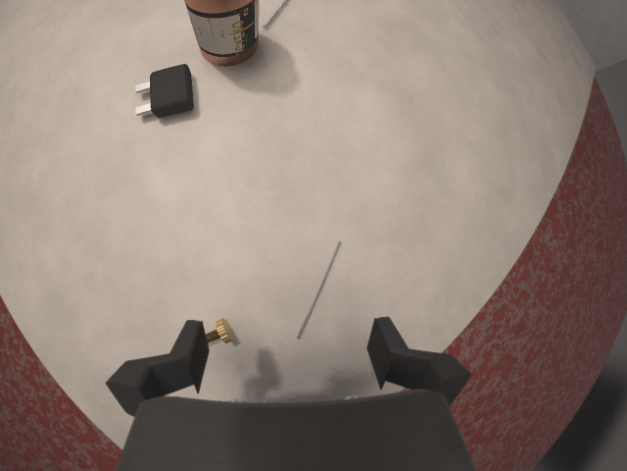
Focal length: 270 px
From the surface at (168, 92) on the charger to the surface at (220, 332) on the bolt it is 19 centimetres.
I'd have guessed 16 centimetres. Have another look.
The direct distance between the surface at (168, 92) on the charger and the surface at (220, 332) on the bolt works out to 19 centimetres.
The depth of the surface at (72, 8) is 15 centimetres.
